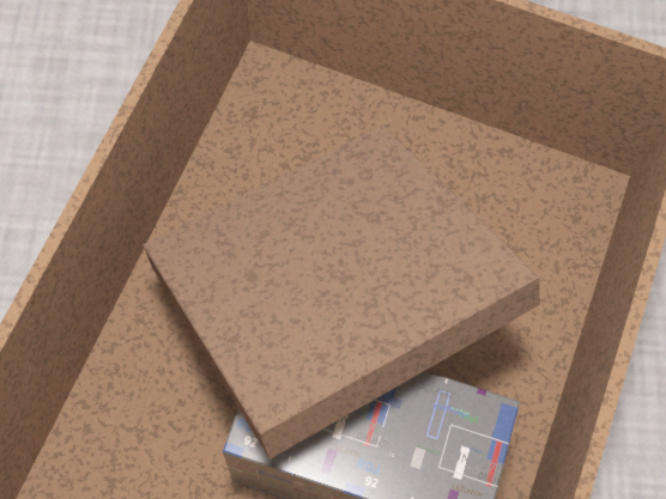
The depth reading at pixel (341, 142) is 62 centimeters.
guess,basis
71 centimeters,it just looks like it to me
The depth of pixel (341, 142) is 62 centimeters.
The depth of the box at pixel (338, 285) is 47 centimeters.
